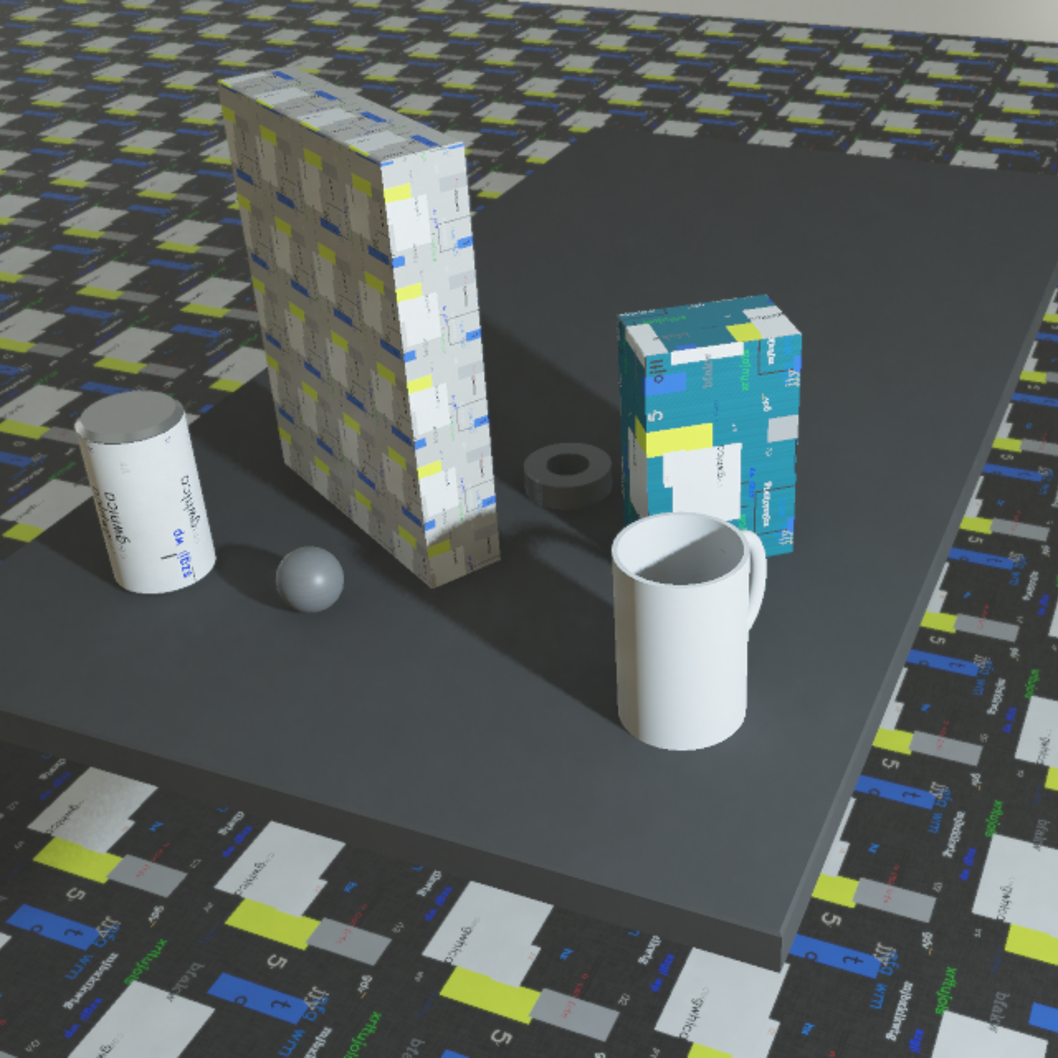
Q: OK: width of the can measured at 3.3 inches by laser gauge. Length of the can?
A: Roughly 6.9 inches
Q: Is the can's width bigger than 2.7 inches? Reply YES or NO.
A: YES
